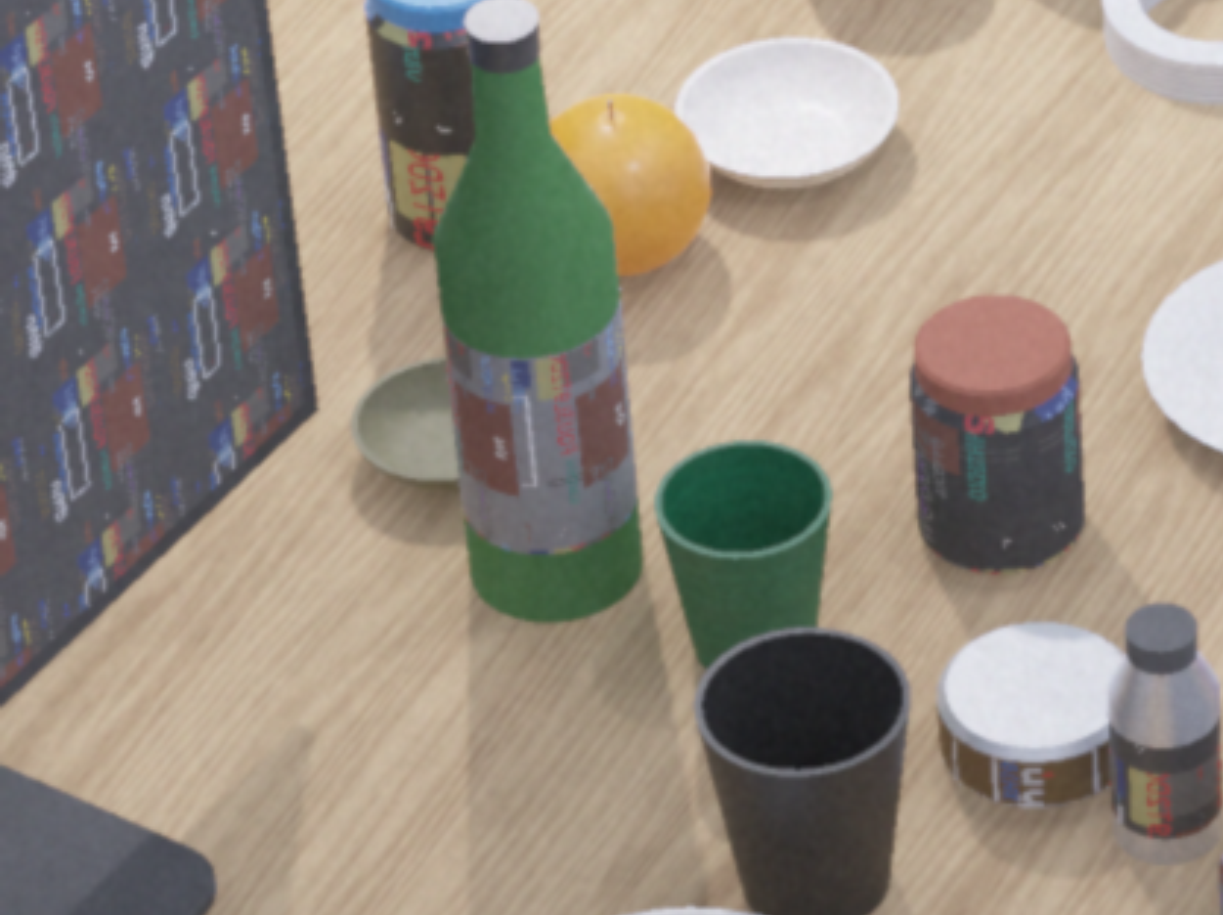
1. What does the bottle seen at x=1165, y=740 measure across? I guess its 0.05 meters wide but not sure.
Approximately 0.04 meters.
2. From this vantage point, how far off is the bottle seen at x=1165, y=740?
Approximately 3.14 meters.
